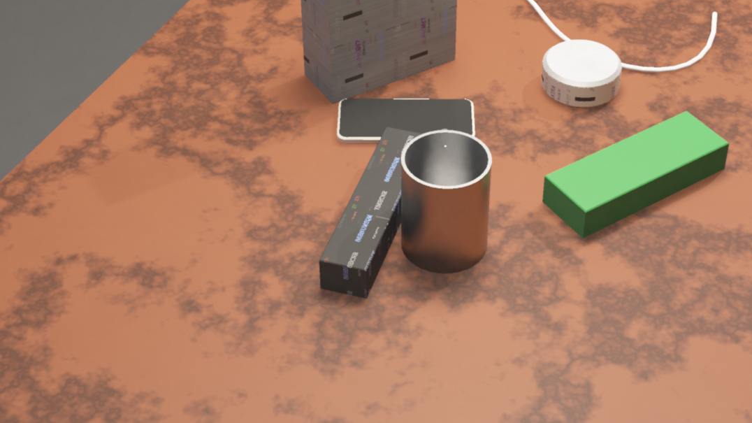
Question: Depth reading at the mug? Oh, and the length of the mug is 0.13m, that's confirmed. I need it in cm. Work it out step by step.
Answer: Real size = 13.0 cm (as stated)
Endpoints: (446, 128), (446, 273)
Size in the image = 273 - 128 = 145 px
Focal length ≈ 1430 px
Depth = focal length * real size / size in the image = 1430 * 13.0 / 145 = 128.2 cm
